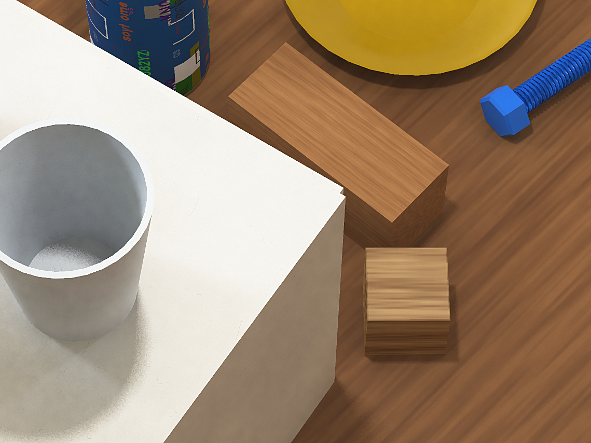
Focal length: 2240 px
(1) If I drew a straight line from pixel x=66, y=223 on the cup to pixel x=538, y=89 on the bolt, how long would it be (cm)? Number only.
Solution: 36
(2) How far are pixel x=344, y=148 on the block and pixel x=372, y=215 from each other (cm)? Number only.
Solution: 4
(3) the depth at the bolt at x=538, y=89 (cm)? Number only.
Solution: 123.7
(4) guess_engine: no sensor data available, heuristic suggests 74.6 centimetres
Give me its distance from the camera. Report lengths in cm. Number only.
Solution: 123.7
